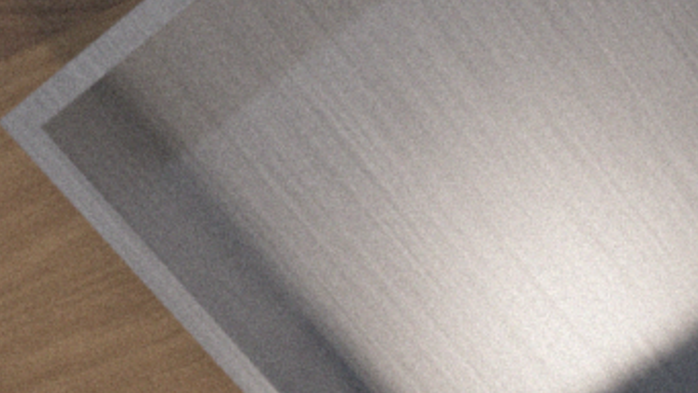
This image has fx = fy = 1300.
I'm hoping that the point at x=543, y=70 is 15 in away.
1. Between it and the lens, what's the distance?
Approximately 13 in.
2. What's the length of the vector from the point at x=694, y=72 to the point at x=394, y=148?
3 in or so.
